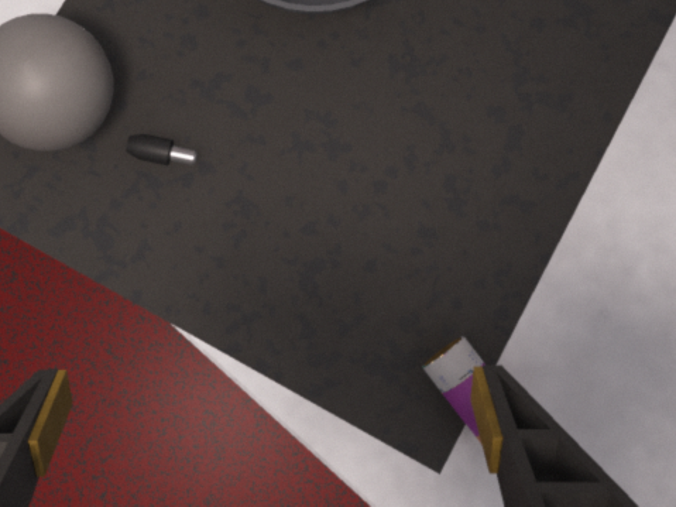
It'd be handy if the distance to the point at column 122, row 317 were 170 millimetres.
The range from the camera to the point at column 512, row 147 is 463 millimetres.
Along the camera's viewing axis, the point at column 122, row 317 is 1160 millimetres out.
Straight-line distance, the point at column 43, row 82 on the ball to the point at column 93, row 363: 822 millimetres.
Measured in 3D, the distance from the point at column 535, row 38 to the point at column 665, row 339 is 176 millimetres.
